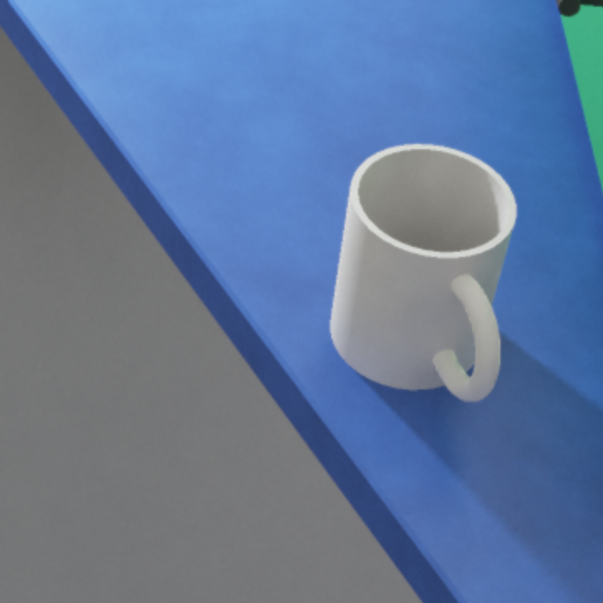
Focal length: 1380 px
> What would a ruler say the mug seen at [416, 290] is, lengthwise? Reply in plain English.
The true length of the mug seen at [416, 290], not its pixel size, is 10.3 cm.
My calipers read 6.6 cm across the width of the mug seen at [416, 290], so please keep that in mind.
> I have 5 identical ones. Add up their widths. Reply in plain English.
That would be 33 cm.
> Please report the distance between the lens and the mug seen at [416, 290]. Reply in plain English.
The z-distance from the camera to the mug seen at [416, 290] is 55.7 cm.
